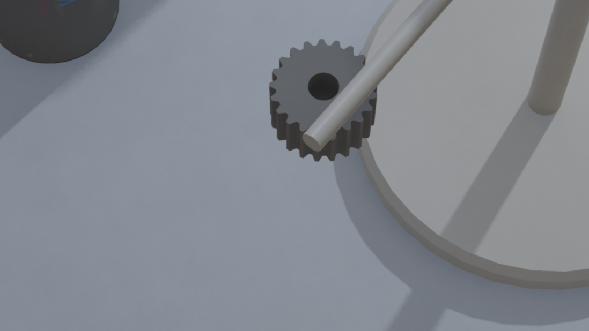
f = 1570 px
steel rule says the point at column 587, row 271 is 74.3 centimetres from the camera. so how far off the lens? 74.3 centimetres
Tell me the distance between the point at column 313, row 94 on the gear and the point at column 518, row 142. about 28.8 centimetres
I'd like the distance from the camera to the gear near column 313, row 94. about 50.2 centimetres
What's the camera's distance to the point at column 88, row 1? about 76.8 centimetres
